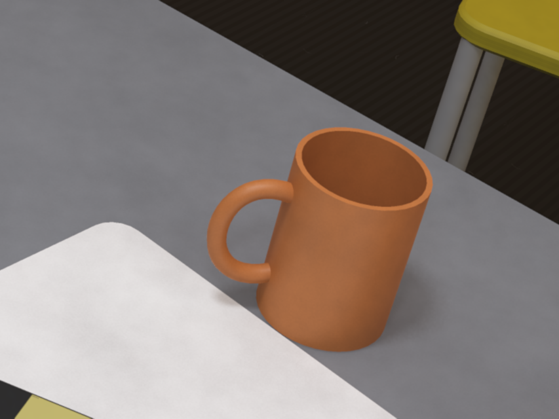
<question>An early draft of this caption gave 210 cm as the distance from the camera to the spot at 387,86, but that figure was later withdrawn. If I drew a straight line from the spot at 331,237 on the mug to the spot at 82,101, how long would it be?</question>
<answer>about 23.7 cm</answer>
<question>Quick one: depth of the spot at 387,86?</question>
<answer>about 269.2 cm</answer>
